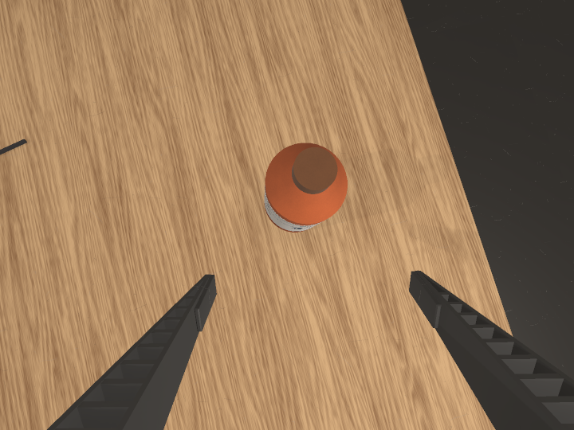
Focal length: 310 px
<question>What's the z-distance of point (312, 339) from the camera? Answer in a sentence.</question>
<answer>It's roughly 0.323 m from the lens.</answer>
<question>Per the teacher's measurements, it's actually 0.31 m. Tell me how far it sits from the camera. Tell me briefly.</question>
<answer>0.31 m.</answer>
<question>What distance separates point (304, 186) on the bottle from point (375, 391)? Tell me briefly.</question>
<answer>Straight line: 0.238 m.</answer>
